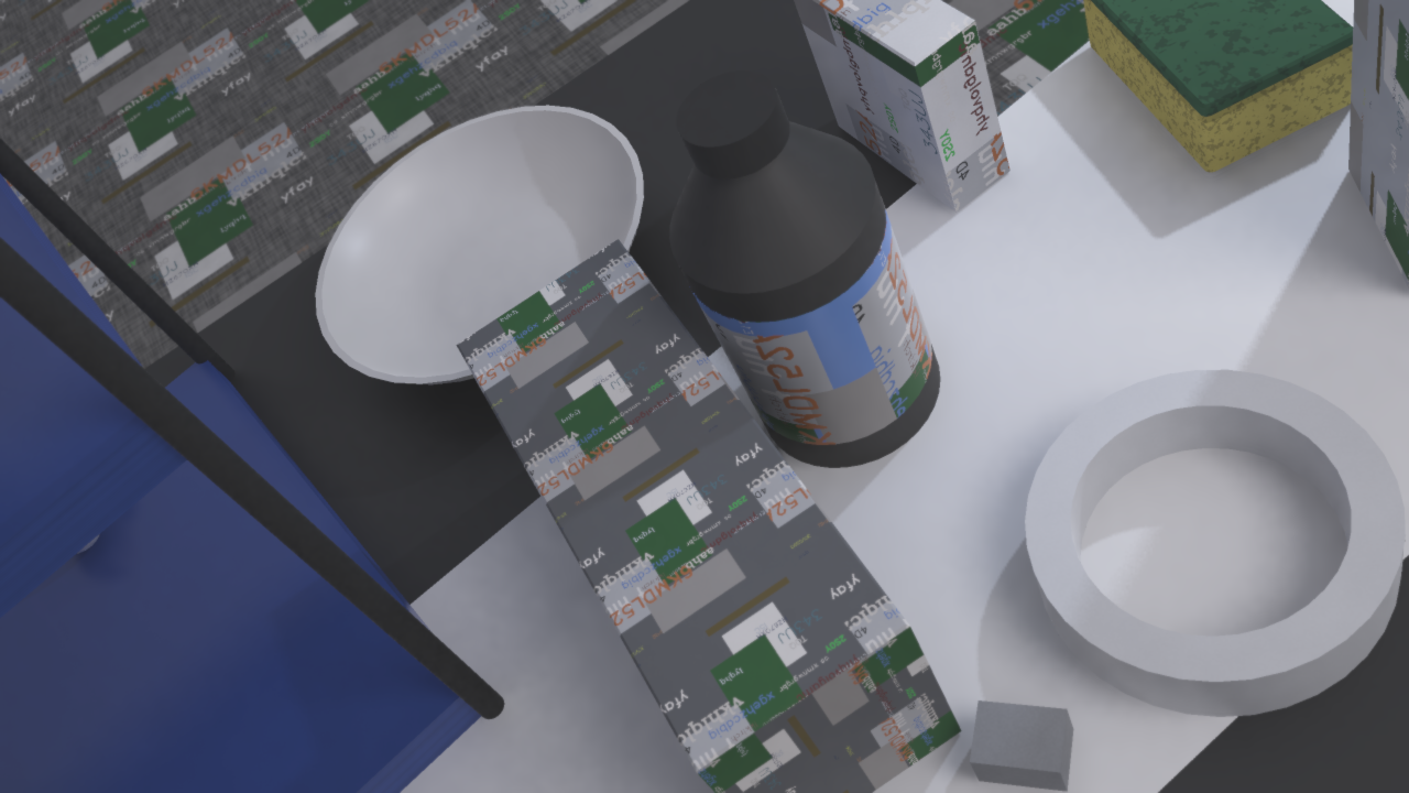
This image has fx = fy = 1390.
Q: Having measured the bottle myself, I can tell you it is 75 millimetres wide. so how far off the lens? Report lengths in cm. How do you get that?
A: True size: about 7.5 cm (given)
Edge pixels: (705, 313), (888, 221)
Apparent size = sqrt((888 - 705)^2 + (313 - 221)^2) = 205 px
Distance from the camera = focal length * true size / apparent size = 1390 * 7.5 / 205 = 50.9 cm
